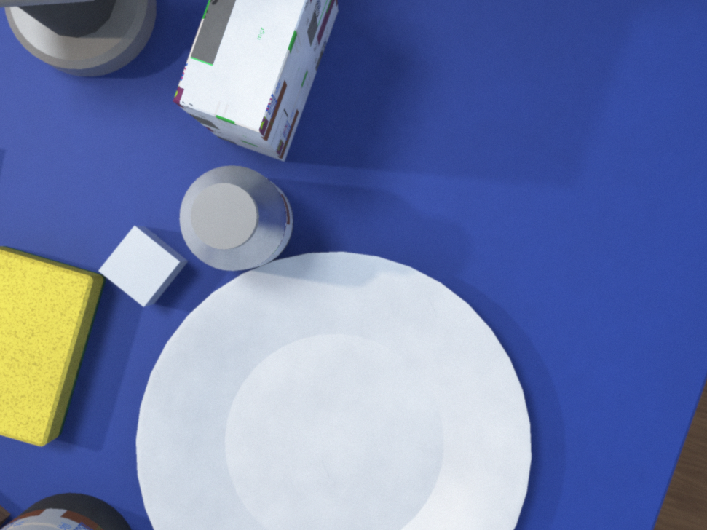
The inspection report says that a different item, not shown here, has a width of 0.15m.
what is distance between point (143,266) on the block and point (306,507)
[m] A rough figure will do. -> 0.16m.
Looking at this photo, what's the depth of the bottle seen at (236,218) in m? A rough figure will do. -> 0.53m.
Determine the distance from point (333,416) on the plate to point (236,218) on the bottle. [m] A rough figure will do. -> 0.16m.
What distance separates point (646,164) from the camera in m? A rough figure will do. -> 0.64m.
